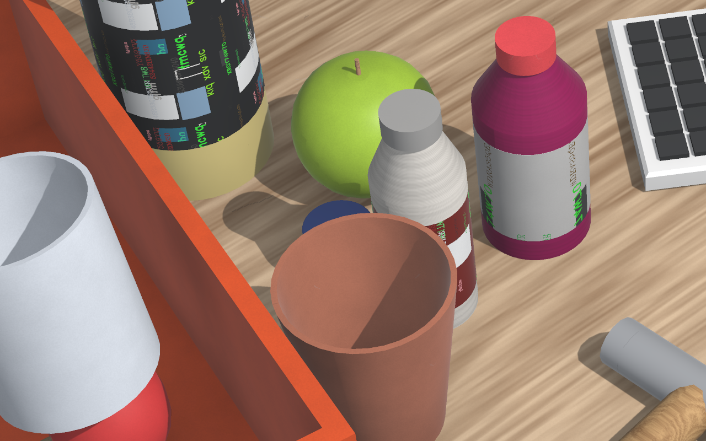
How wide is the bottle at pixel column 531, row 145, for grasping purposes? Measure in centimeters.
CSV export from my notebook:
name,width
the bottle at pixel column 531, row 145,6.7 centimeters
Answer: 6.7
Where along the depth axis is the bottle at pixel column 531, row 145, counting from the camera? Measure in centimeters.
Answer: 116.7
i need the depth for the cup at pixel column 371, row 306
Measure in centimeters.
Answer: 115.9
